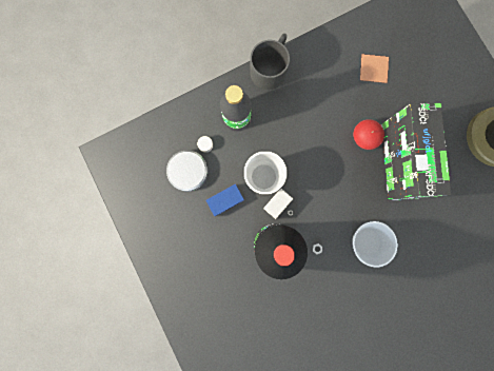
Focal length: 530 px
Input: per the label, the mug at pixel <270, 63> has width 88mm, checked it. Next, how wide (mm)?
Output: 88mm.
